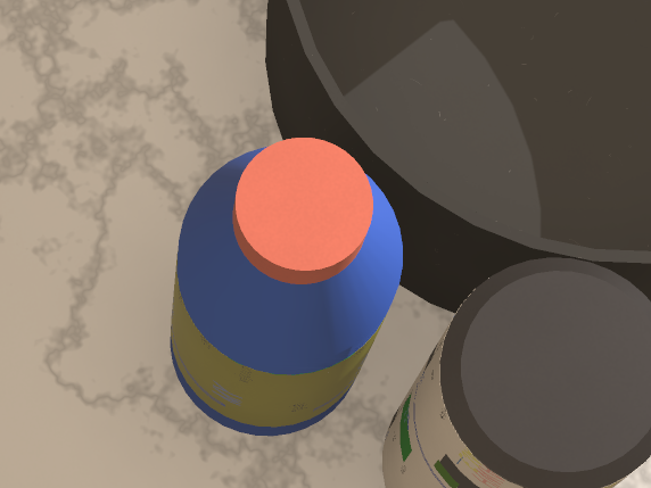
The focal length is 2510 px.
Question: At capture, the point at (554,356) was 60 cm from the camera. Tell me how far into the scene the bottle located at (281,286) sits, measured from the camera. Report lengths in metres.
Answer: 0.607 metres

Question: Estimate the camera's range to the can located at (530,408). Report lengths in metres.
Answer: 0.596 metres

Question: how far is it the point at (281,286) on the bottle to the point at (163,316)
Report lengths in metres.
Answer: 0.142 metres

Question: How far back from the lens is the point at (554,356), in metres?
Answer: 0.6 metres

